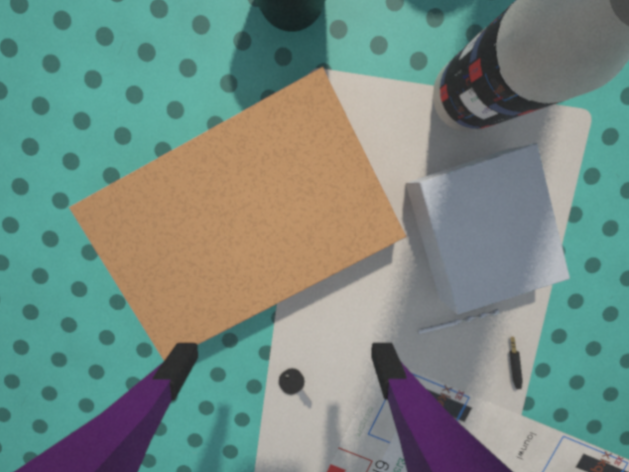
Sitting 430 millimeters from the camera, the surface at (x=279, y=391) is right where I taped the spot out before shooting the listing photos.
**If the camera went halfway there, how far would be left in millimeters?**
215

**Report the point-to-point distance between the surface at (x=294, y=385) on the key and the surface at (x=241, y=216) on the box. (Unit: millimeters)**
217

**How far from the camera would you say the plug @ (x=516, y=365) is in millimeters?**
417

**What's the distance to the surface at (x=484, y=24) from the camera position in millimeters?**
378

